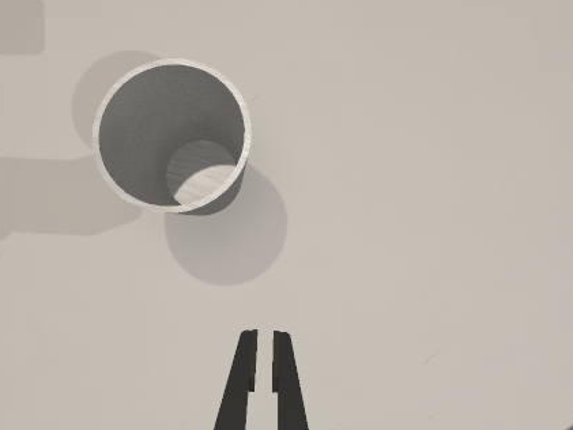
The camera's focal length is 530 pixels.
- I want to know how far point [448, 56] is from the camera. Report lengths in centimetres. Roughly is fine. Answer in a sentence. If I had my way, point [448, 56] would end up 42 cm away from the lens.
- In camera coordinates, point [448, 56] has a depth of 35 cm.
